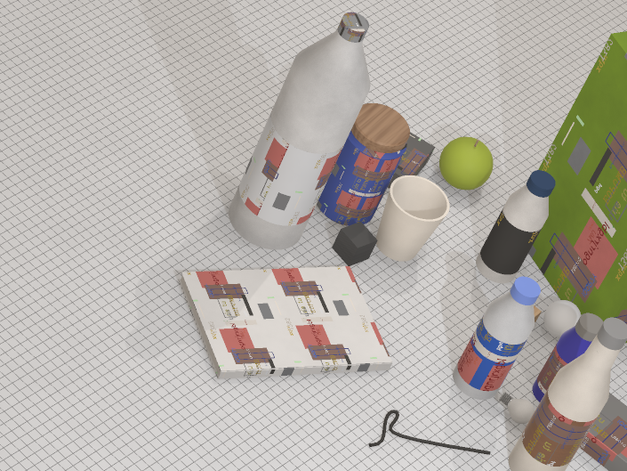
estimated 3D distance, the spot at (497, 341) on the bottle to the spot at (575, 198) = 25 cm
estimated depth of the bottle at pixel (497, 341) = 318 cm
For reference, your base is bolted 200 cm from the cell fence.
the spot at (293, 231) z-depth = 329 cm
